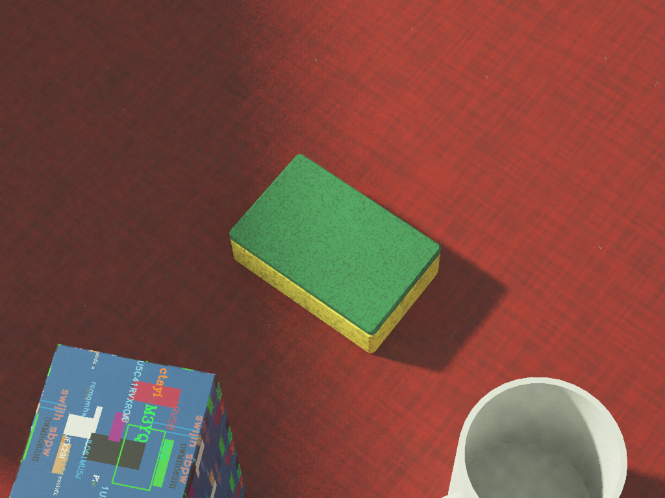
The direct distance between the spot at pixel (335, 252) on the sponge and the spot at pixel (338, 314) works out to 3.4 centimetres.
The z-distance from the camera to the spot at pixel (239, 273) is 79.2 centimetres.
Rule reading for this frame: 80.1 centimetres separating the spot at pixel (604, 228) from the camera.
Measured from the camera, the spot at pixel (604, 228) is 80.1 centimetres away.
